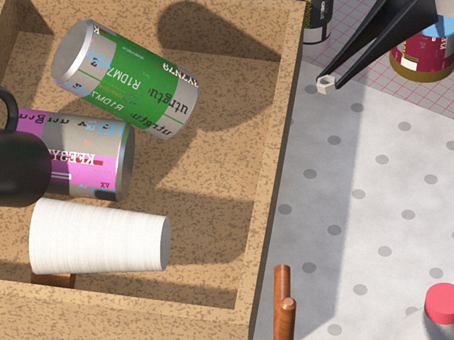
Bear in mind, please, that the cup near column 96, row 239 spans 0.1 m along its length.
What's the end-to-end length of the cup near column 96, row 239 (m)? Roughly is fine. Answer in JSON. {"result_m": 0.1}
